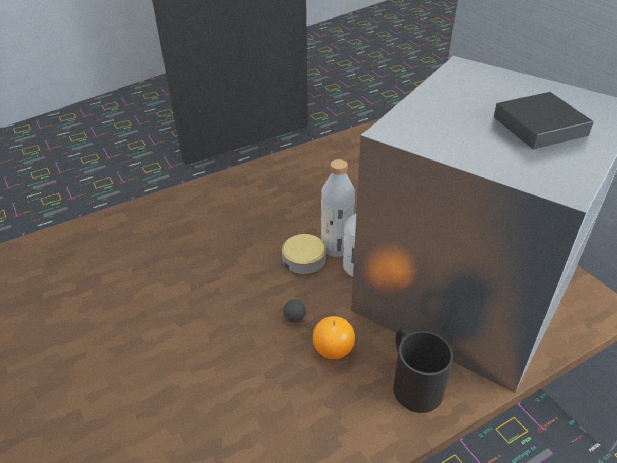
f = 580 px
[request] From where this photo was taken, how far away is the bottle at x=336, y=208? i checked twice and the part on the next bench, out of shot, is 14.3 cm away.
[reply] 106.1 cm
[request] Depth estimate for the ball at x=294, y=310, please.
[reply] 99.1 cm
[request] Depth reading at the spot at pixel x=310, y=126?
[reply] 283.4 cm
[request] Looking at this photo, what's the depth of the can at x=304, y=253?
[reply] 109.8 cm
